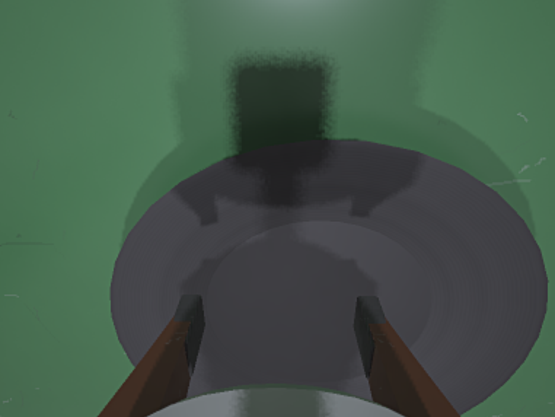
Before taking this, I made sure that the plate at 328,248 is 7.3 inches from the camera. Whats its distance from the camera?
Using the given value, 7.3 inches.
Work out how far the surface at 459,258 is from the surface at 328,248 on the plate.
2.6 inches
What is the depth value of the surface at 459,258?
7 inches from the camera.
